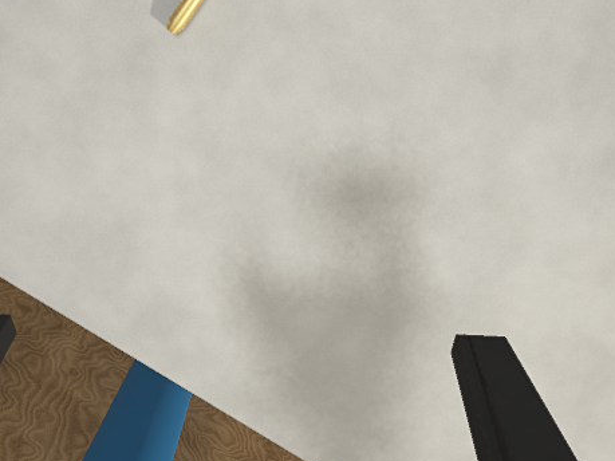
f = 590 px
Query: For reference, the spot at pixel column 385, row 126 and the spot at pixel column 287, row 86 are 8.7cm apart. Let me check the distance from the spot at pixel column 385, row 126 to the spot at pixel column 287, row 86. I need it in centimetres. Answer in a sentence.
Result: Taking depth into account, the spot at pixel column 385, row 126 and the spot at pixel column 287, row 86 are 8.7cm apart.
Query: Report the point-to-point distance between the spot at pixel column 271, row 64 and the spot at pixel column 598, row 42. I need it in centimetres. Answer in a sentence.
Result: Measured point to point, the spot at pixel column 271, row 64 and the spot at pixel column 598, row 42 are 26.2cm apart.
